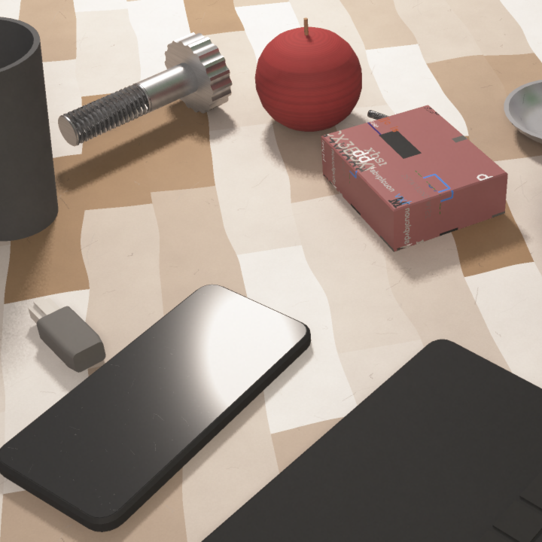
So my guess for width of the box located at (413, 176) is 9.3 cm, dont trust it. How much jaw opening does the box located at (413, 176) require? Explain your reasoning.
Depth ≈ 62.0 cm
Edges: (345, 198), (481, 151)
Size in the image = √((481 - 345)² + (198 - 151)²) = 144 px
Focal length ≈ 1100 px
Actual size = depth × size in the image / focal length = 62.0 × 144 / 1100 = 8.1 cm
